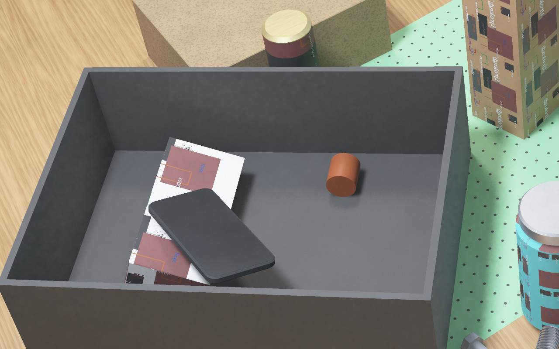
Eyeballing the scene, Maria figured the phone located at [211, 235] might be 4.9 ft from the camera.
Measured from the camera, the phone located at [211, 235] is 4.6 ft away.
